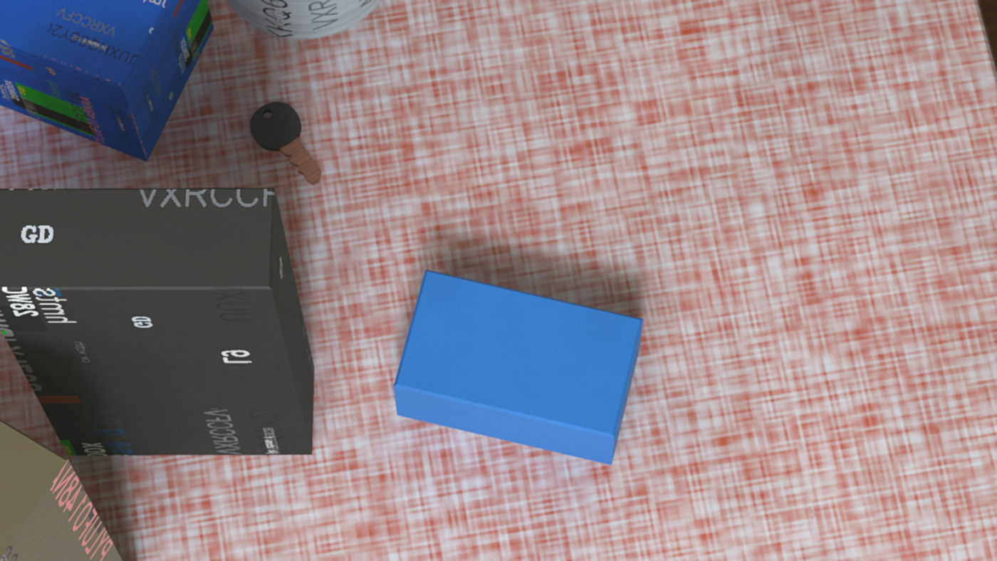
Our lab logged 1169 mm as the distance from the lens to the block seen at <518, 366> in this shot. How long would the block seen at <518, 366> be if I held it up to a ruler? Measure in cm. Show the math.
Distance from the camera ≈ 116.9 cm (your figure)
Edges: (406, 340), (628, 392)
Size in pixels = √((628 − 406)² + (392 − 340)²) = 228 px
Focal length ≈ 2690 px
Actual size = distance from the camera × size in pixels ÷ focal length = 116.9 × 228 ÷ 2690 = 9.9 cm
